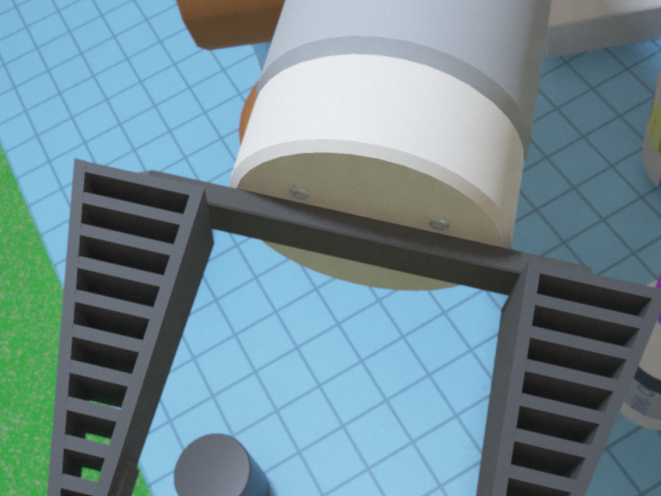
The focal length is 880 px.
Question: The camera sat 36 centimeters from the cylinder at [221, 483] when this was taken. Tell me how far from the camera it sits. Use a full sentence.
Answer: Along the camera's viewing axis, the cylinder at [221, 483] is 36 centimeters out.

